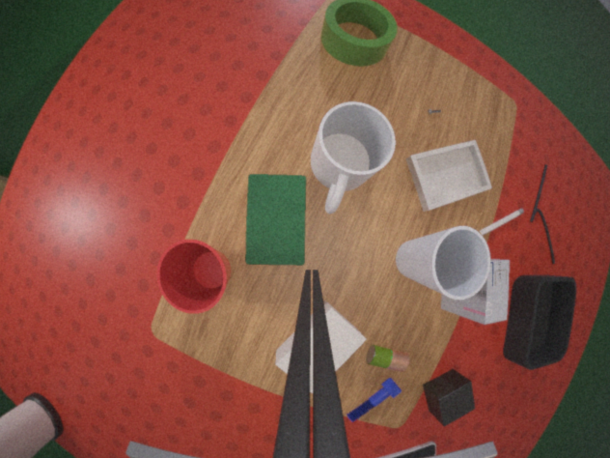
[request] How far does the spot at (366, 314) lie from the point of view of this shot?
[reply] 35 centimetres
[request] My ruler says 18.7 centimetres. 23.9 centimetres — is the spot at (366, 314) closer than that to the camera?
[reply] Yes
